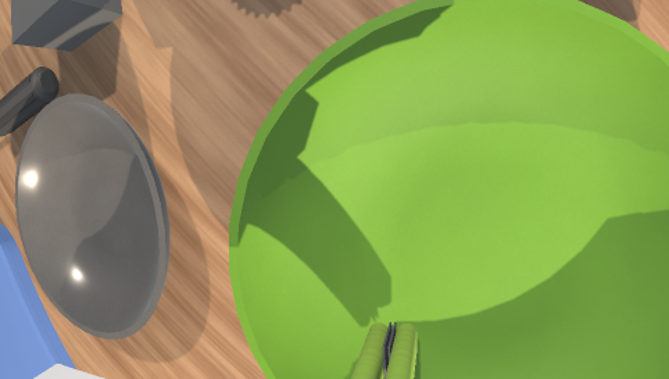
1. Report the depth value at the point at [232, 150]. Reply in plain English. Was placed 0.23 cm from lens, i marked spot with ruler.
Roughly 15.1 cm. The 0.23 cm figure must have the wrong number or unit.
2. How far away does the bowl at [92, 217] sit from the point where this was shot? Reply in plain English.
Its depth is about 17 cm.
